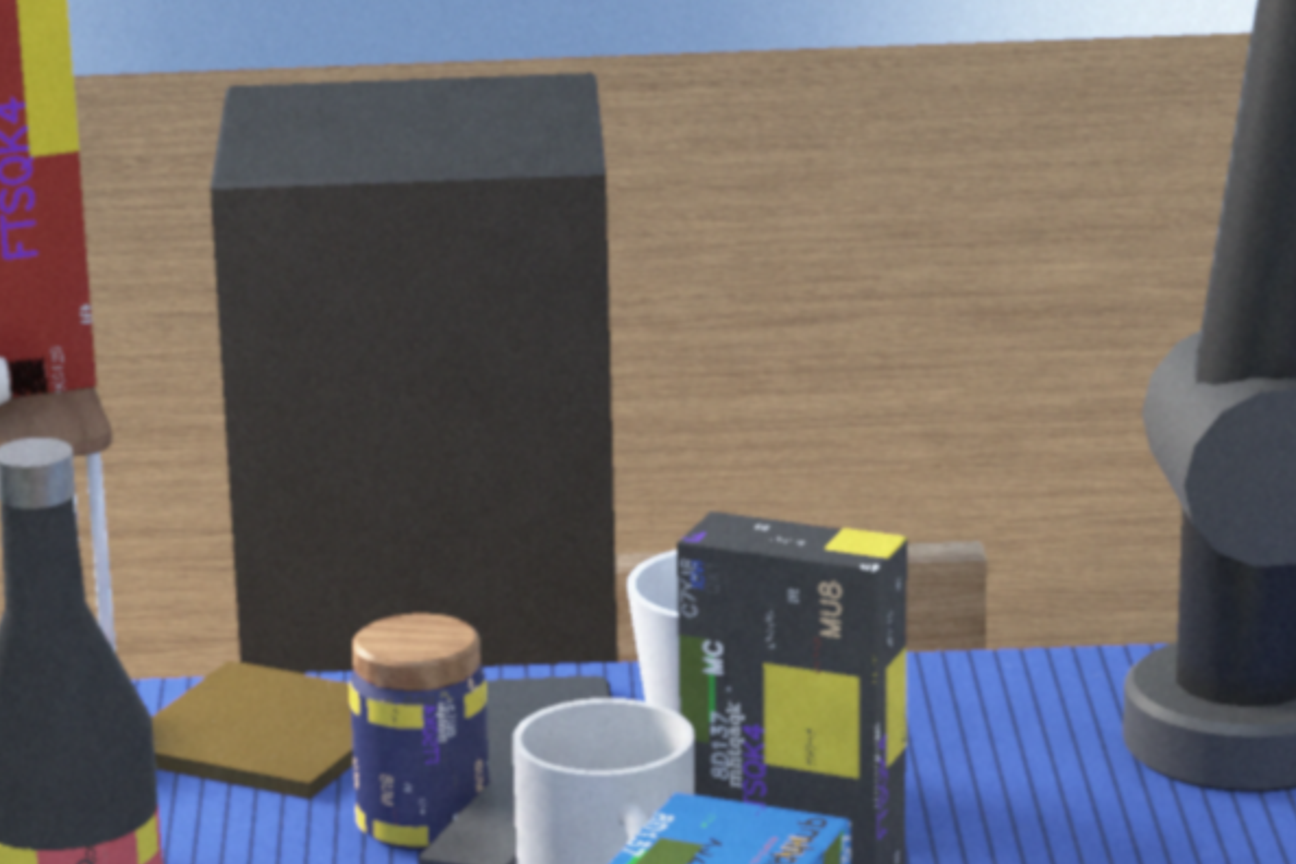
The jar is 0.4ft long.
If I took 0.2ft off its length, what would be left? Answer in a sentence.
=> That would be 0.2ft.
